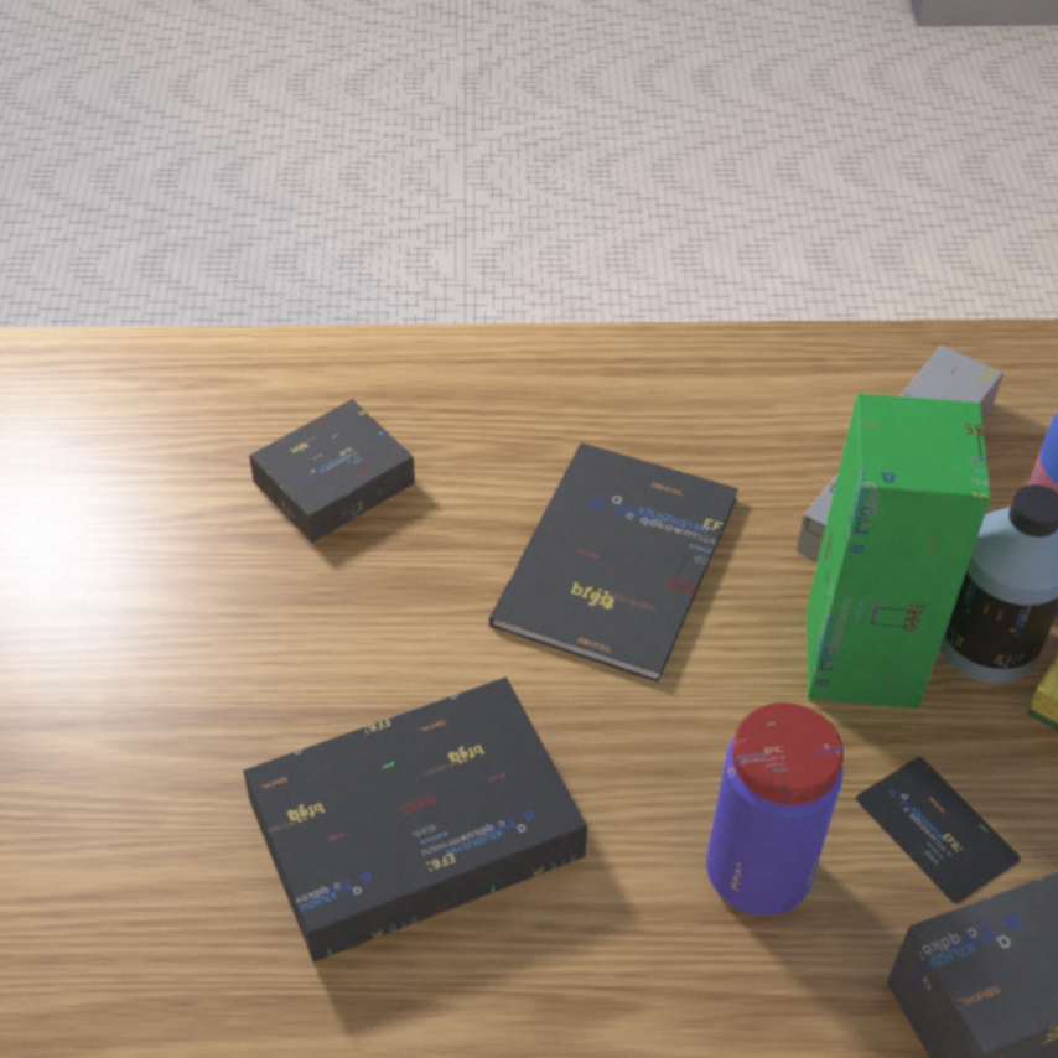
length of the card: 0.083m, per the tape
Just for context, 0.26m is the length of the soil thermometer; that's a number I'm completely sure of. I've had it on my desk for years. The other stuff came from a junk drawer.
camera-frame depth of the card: 0.984m
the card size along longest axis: 0.083m
